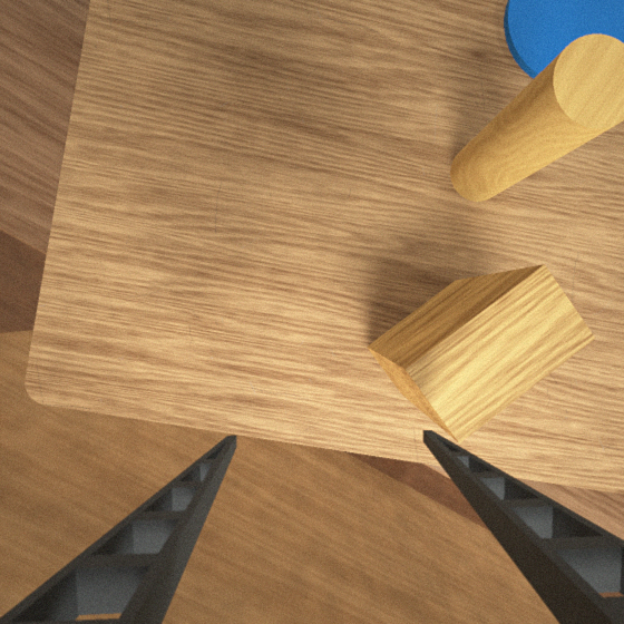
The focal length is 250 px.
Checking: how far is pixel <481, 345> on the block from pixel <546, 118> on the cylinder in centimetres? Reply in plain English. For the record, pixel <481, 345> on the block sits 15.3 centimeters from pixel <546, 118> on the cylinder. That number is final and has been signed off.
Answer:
Straight-line distance, pixel <481, 345> on the block to pixel <546, 118> on the cylinder: 15.3 centimeters.
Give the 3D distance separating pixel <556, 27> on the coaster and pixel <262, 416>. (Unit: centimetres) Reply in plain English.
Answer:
The segment joining pixel <556, 27> on the coaster and pixel <262, 416> has a length of 49.5 centimeters.
